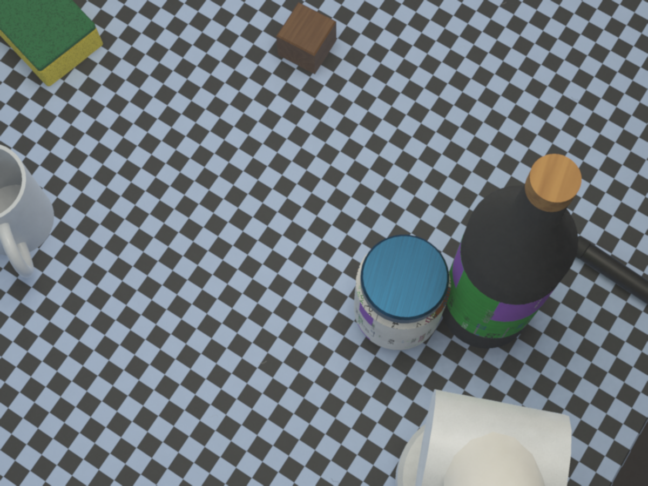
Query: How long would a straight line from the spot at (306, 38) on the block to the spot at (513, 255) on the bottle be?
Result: 0.338 m
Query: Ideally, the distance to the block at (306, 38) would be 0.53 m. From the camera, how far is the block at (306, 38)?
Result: 0.953 m
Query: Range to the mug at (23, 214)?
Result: 0.873 m
